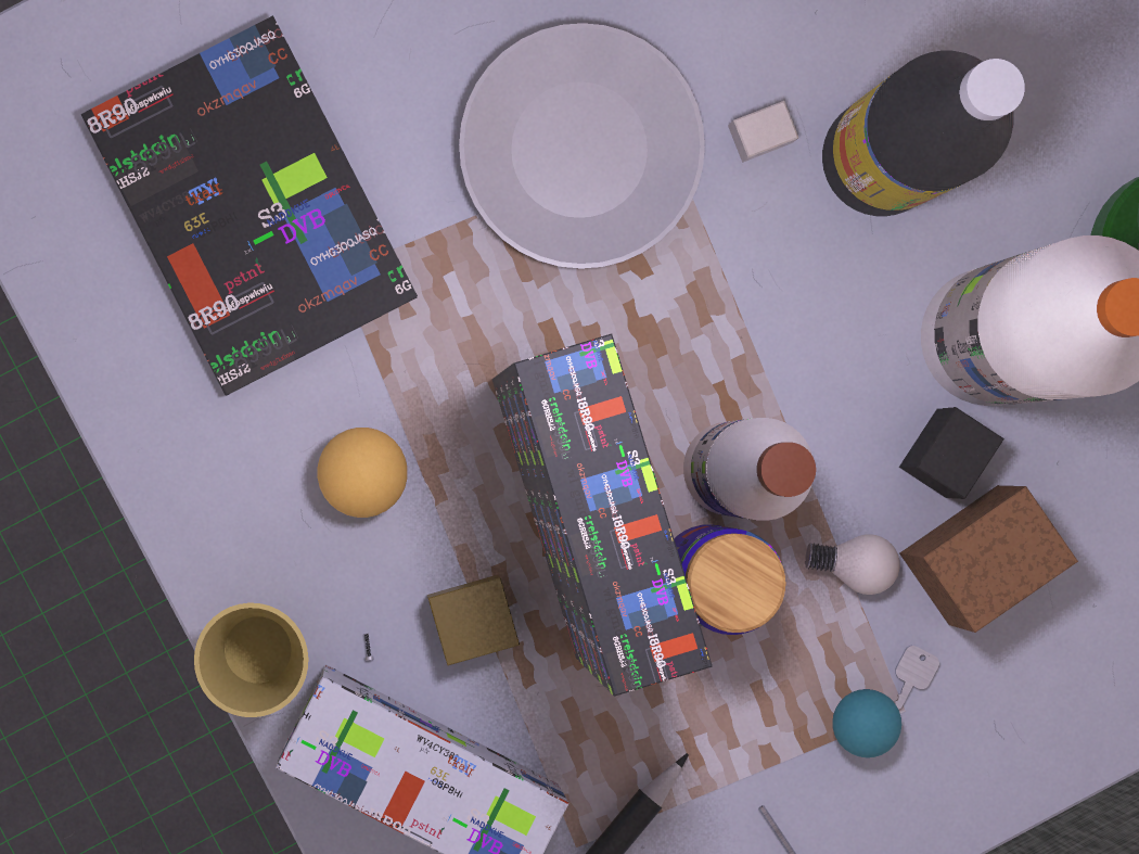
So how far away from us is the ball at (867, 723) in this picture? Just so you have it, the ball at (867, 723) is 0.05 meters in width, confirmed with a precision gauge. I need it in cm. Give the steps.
True size = 5.0 cm (your figure)
Edge pixels: (832, 723), (900, 723)
Size in pixels = 900 - 832 = 68 px
Focal length ≈ 2550 px
Depth = focal length × true size / size in pixels = 2550 × 5.0 / 68 = 187.5 cm
